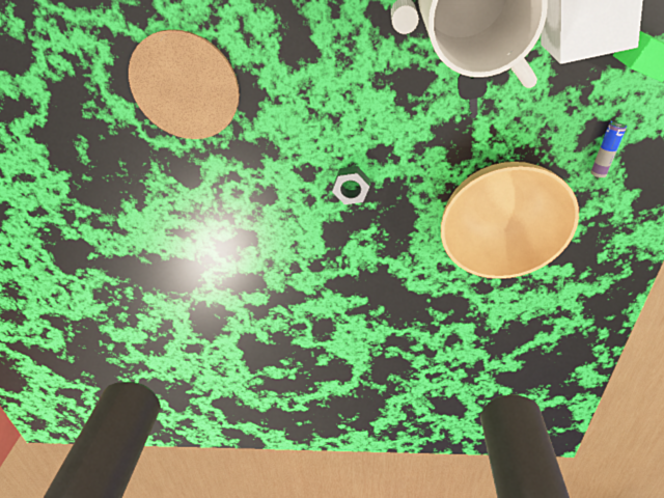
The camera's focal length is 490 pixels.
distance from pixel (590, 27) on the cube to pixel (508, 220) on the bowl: 0.204 m
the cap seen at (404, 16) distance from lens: 0.37 m
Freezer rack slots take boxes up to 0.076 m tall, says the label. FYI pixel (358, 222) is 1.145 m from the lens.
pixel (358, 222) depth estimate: 1.145 m
